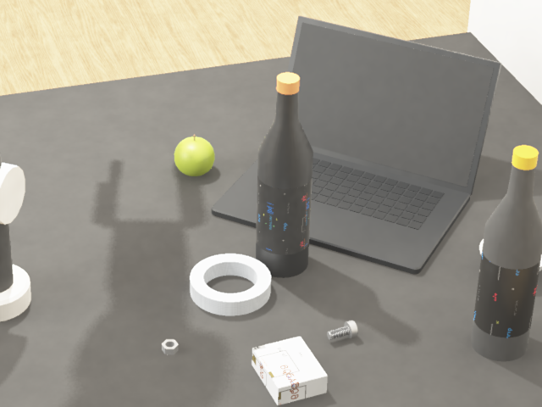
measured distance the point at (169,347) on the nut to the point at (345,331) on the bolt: 0.8 feet
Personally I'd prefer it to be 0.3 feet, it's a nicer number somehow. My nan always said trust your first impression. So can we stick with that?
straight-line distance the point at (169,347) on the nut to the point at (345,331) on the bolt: 0.8 feet
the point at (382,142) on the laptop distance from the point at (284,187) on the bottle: 1.1 feet
